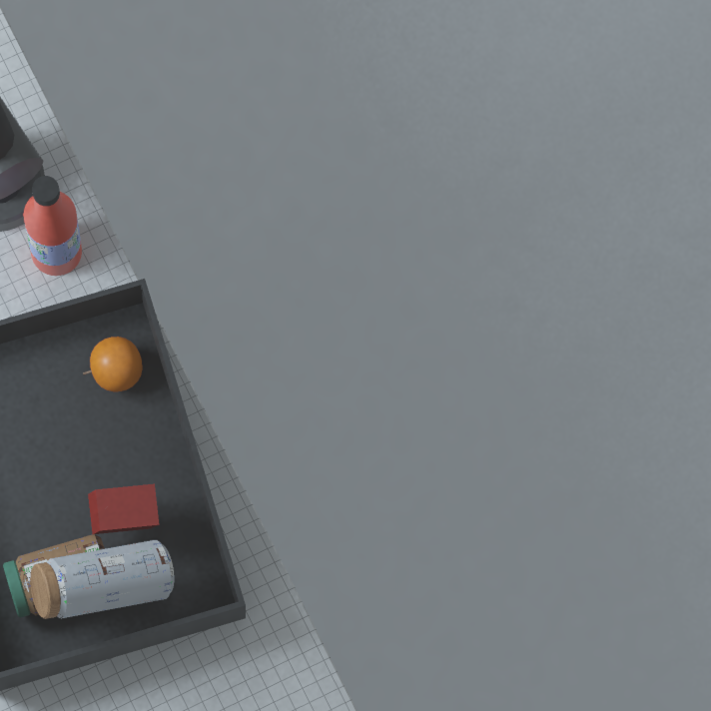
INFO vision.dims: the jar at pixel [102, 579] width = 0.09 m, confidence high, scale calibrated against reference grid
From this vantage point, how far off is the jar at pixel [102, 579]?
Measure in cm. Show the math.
Physical span = 9.0 cm (your figure)
Edge pixels: (96, 550), (107, 609)
Span in pixels = √((107 − 96)² + (609 − 550)²) = 60 px
Focal length ≈ 3400 px
Depth = focal length × physical span / span in pixels = 3400 × 9.0 / 60 = 510.0 cm
